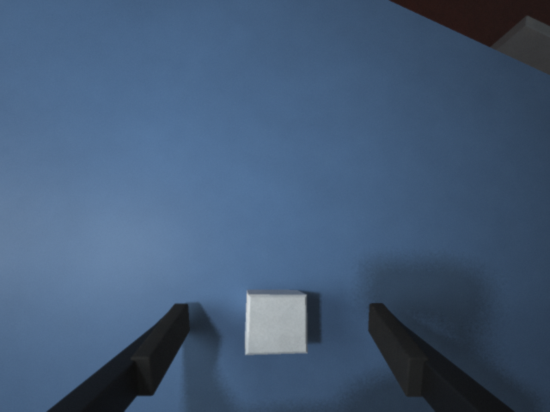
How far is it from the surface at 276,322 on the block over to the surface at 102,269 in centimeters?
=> The distance from the surface at 276,322 on the block to the surface at 102,269 is 9.8 cm.
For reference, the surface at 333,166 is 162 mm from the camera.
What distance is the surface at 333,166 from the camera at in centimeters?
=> The distance from the camera to the surface at 333,166 is 16.2 cm.
